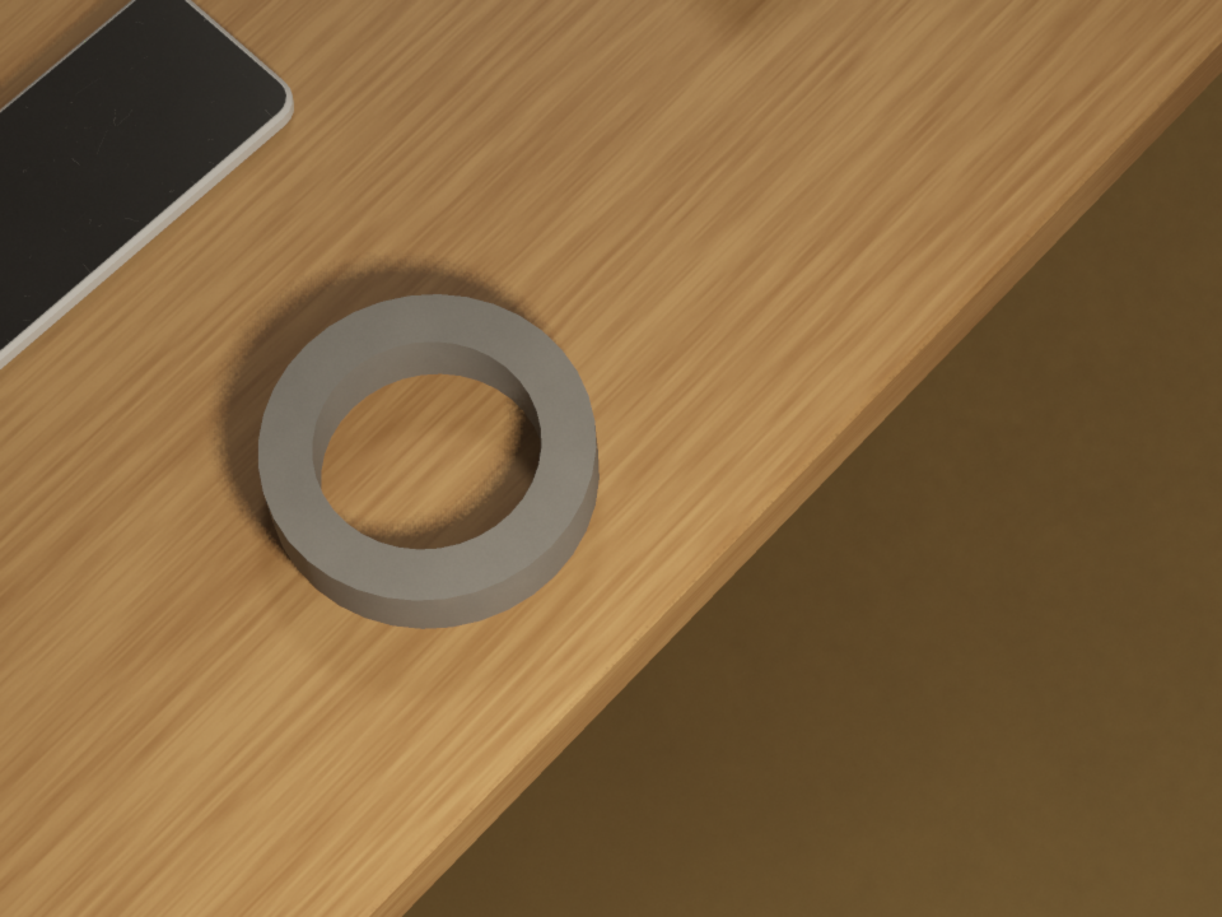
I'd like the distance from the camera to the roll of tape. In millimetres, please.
1133
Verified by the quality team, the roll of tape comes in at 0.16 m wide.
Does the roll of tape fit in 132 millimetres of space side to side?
No.
